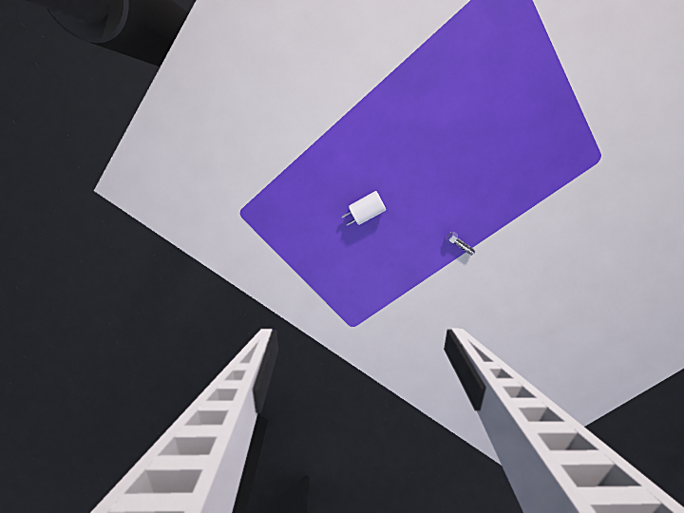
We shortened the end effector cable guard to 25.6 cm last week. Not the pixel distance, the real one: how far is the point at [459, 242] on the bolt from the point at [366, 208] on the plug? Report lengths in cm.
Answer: 14.6 cm
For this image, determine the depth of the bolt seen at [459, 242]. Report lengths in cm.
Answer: 42 cm
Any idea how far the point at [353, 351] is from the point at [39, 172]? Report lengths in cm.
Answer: 133 cm
